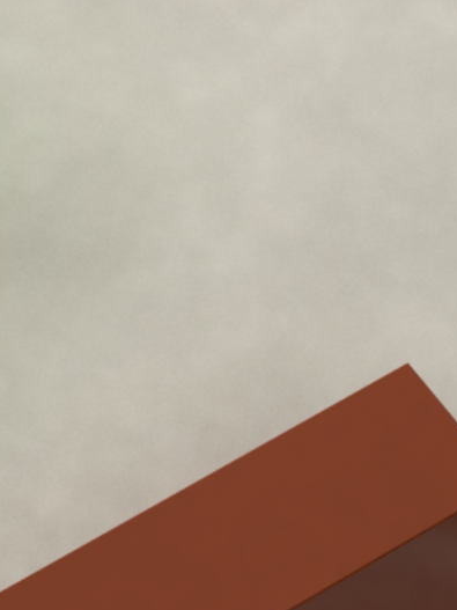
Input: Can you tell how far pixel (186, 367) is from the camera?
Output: About 81 centimeters
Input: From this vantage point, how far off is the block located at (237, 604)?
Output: About 70.6 centimeters
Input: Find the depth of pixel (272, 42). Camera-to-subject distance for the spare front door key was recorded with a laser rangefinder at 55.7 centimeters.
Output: About 87.2 centimeters
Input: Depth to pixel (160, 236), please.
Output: About 83.4 centimeters
